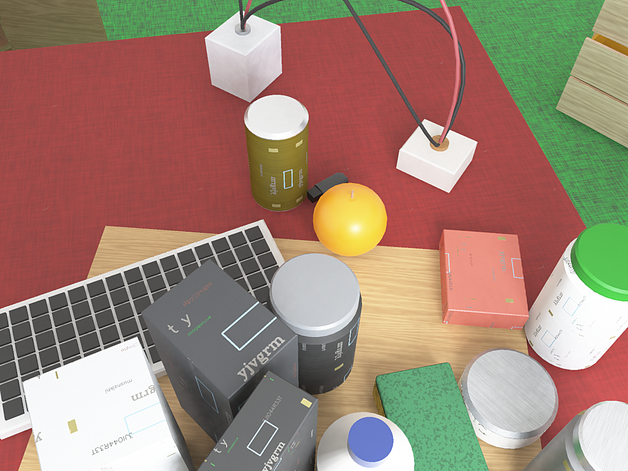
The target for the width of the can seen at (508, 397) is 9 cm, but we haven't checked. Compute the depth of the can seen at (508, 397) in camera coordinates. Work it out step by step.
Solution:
Physical size ≈ 8.4 cm
Endpoints: (468, 412), (552, 381)
Apparent size = √((552 - 468)² + (412 - 381)²) = 90 px
Focal length ≈ 610 px
Depth = focal length · physical size / apparent size = 610 · 8.4 / 90 = 56.9 cm
